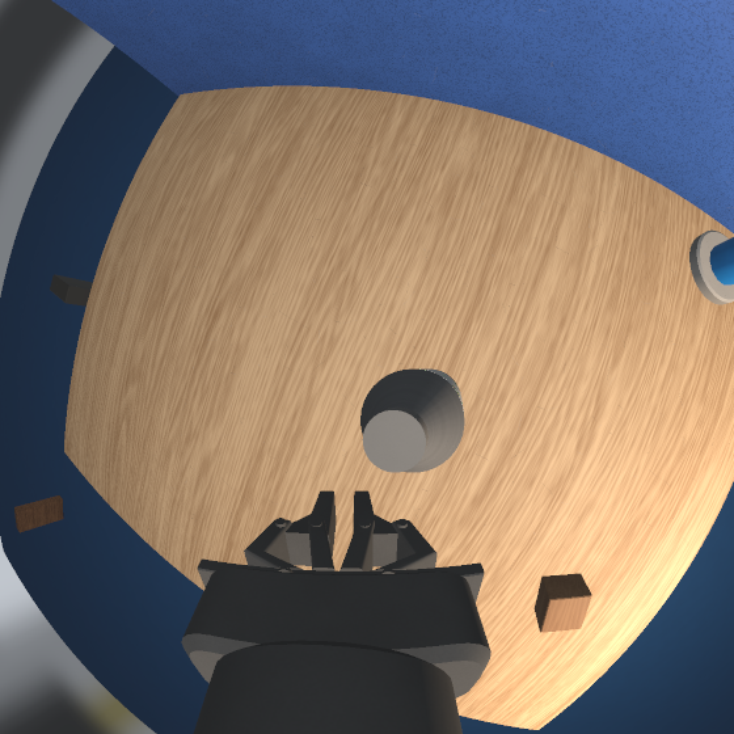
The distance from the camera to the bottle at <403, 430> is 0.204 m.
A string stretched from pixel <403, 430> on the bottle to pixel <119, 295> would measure 0.741 m.
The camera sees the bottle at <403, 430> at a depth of 0.204 m.
